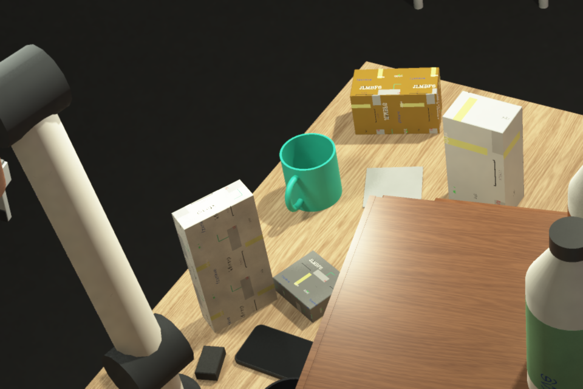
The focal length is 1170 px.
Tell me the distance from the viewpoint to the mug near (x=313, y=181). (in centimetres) About 173cm from the camera.
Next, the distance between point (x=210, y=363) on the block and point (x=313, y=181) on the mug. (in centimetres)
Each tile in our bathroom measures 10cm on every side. Around 33cm.
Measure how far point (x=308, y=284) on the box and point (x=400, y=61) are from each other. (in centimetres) About 193cm apart.
